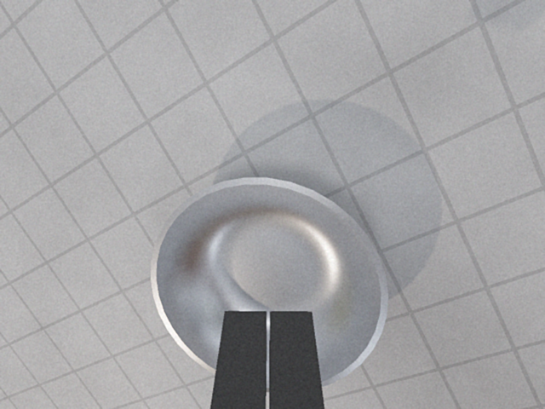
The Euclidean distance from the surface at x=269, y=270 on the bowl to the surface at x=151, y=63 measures 4.9 inches.
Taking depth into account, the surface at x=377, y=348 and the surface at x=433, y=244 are 2.7 inches apart.
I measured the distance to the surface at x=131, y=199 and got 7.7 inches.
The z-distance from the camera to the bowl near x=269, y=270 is 7.4 inches.
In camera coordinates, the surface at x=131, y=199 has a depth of 7.7 inches.
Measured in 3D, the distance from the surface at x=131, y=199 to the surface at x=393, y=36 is 6.3 inches.
